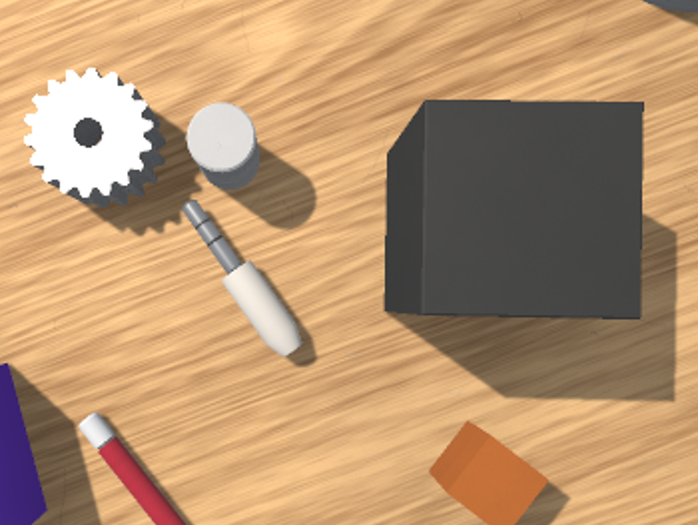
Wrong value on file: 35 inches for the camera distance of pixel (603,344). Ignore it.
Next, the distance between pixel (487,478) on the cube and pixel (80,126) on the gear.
7.1 inches
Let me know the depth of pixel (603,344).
8.8 inches
